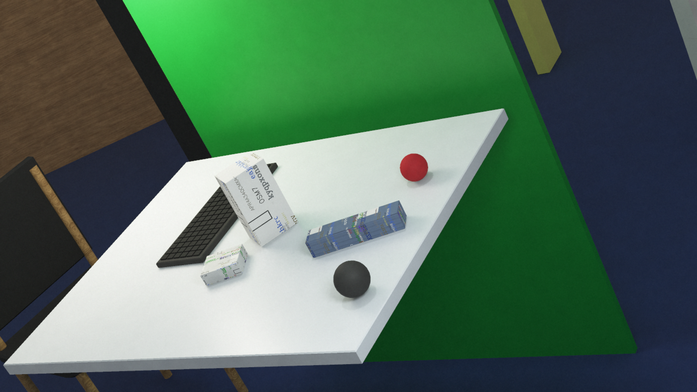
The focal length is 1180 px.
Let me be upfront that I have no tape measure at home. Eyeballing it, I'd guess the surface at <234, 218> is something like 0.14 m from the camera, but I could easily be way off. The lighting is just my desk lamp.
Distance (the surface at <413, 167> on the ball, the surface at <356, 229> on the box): 0.19 m
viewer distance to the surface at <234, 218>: 2.59 m
